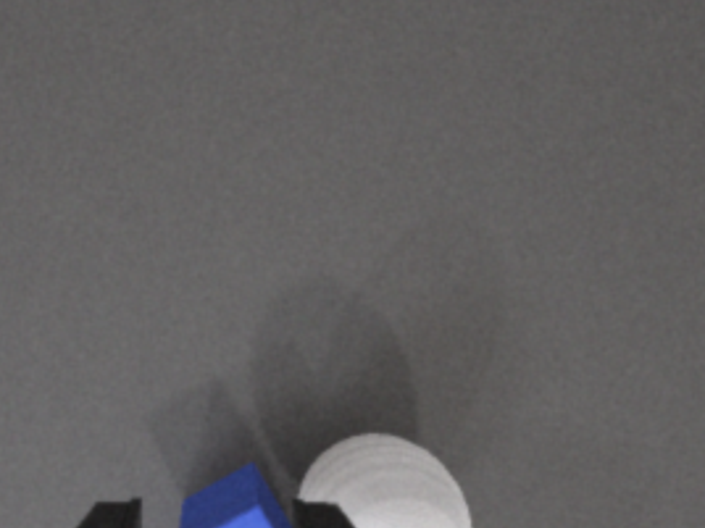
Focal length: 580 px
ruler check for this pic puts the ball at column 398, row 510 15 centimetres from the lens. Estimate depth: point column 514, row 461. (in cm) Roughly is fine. About 20 centimetres.
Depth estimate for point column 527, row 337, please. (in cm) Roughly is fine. About 20 centimetres.
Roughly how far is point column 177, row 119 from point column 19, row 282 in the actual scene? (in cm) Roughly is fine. About 7 centimetres.
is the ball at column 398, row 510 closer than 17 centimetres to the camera Yes.
